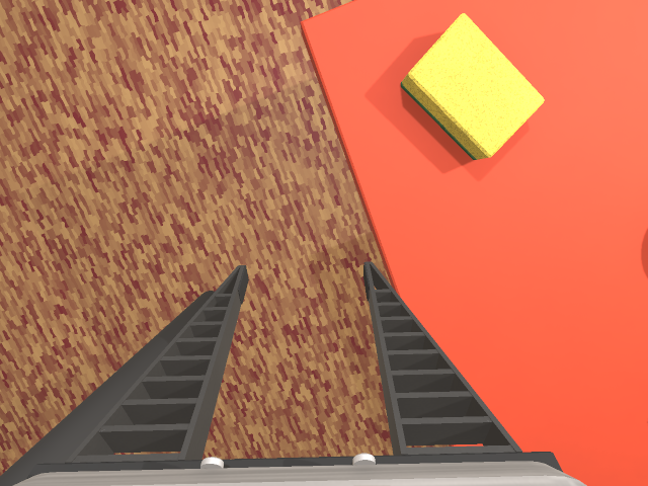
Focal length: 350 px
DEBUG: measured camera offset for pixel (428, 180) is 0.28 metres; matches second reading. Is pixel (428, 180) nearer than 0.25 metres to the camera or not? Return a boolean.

false

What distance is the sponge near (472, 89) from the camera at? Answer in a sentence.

The depth is 0.244 metres.

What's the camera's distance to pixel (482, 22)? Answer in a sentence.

That's 0.263 metres.

